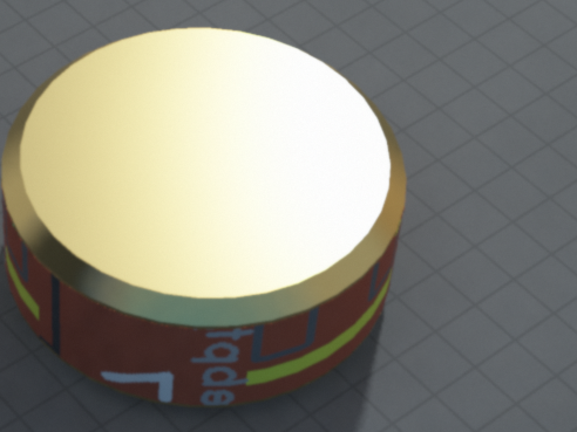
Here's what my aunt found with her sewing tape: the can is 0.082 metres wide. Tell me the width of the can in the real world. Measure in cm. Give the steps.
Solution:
Actual size: about 8.2 cm (from the question)
There's nothing to calculate: the width is 8.2 cm.
